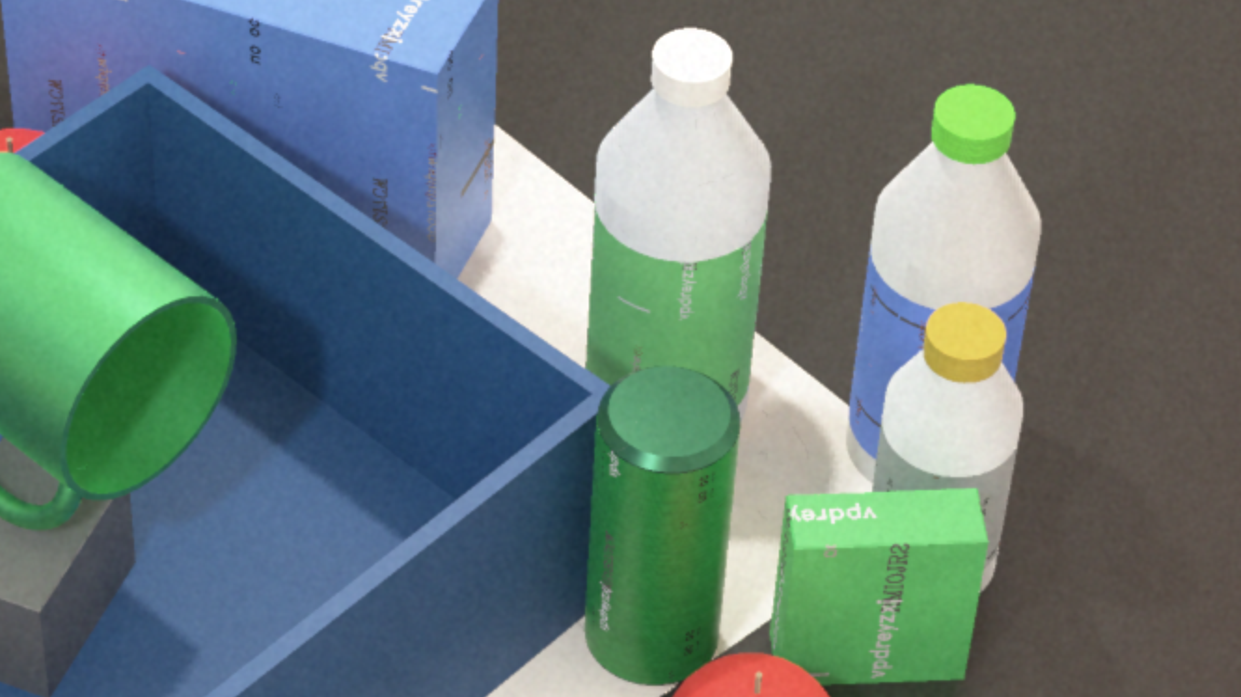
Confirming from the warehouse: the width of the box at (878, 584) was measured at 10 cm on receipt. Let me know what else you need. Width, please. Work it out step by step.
Physical span ≈ 10.0 cm (as stated)
Answer: 10.0 cm
